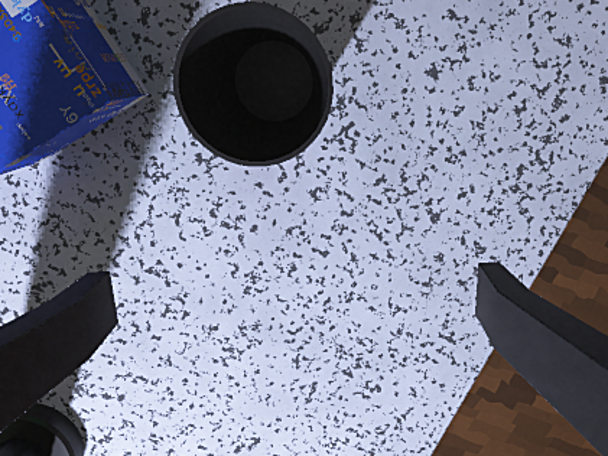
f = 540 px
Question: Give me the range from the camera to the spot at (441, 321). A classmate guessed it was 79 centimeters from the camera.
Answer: 44.5 centimeters

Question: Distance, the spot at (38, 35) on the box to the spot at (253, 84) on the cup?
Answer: 13.6 centimeters

